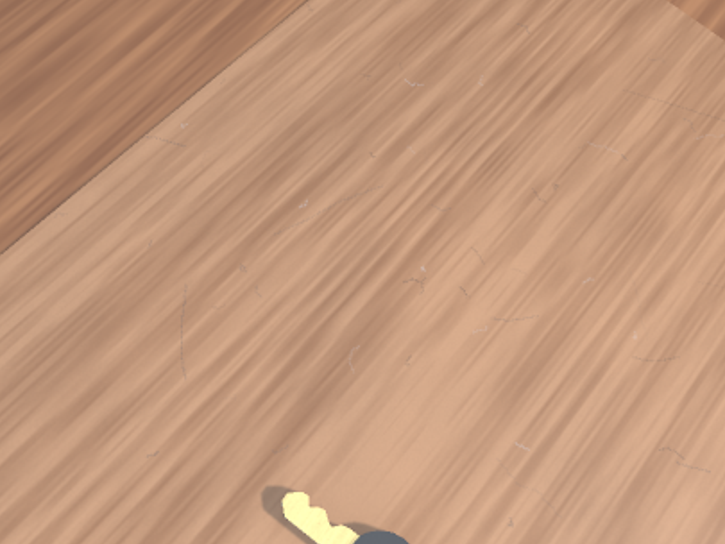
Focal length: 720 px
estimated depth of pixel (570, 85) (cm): 26.5
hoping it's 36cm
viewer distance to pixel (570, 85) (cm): 26.5
